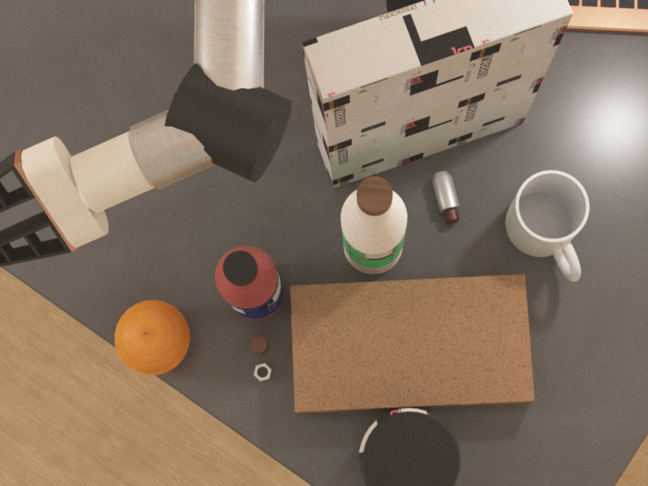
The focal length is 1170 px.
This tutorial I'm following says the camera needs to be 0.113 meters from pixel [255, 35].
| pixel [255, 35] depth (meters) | 0.878 |
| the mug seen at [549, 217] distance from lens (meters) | 1.187 |
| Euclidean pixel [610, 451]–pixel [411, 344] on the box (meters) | 0.222 |
